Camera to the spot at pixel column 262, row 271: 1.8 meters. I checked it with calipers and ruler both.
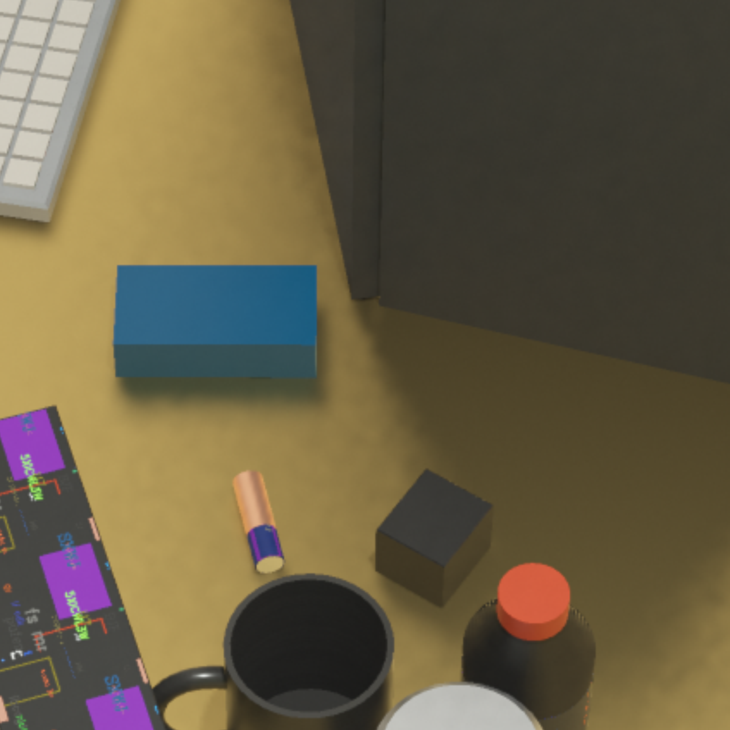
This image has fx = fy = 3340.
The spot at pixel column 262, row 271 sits 1.8 meters from the camera.
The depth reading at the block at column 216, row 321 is 1.8 meters.
